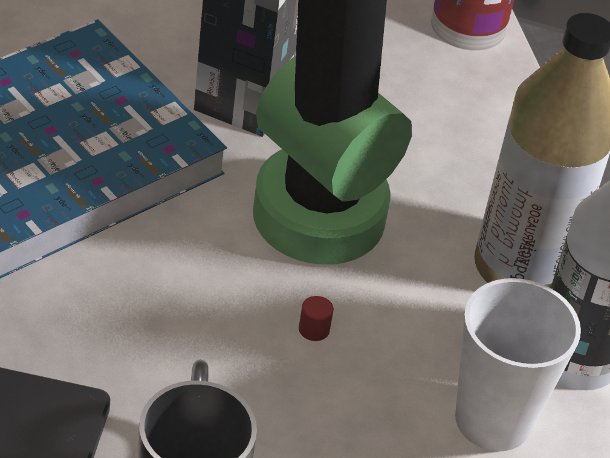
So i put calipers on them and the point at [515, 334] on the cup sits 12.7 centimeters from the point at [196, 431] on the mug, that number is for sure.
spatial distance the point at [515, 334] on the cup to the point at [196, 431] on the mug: 12.7 centimeters
